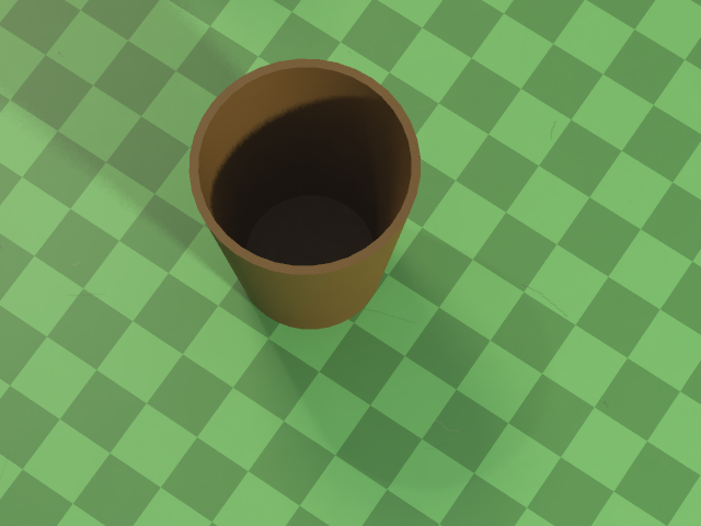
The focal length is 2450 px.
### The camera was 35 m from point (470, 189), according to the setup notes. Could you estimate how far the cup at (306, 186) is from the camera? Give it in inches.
~34.3 inches

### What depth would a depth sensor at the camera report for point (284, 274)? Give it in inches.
~30.5 inches

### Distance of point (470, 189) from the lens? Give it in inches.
I think there's been a mix-up: it looks like 34.7 inches, not 35 m.

